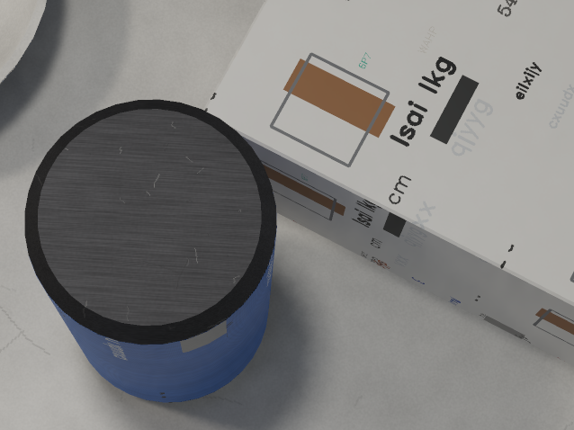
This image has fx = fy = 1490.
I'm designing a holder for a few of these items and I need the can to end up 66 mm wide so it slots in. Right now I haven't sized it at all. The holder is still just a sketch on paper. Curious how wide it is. 64 mm
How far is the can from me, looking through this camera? 384 mm
